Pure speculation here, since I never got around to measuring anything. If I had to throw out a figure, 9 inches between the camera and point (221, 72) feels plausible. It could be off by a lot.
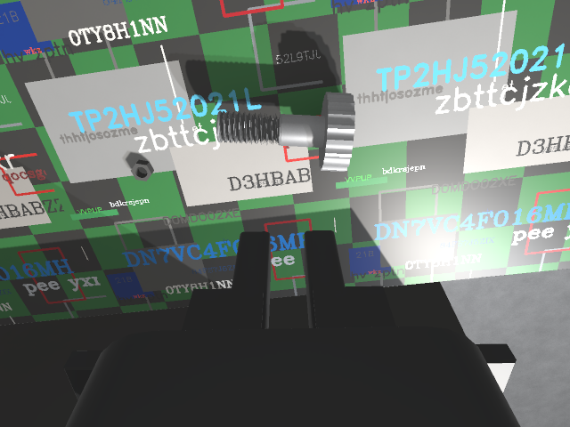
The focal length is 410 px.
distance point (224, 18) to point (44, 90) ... 5 inches.
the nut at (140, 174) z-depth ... 12 inches.
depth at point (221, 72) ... 10 inches.
